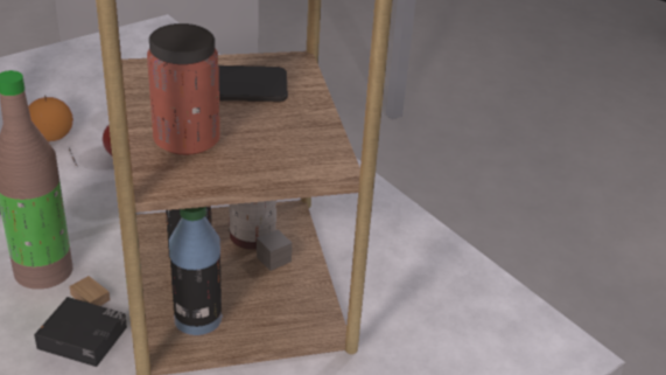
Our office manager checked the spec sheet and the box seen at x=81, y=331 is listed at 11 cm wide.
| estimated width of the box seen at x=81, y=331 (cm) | 11 |
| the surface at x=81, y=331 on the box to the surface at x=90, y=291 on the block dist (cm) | 10.2 |
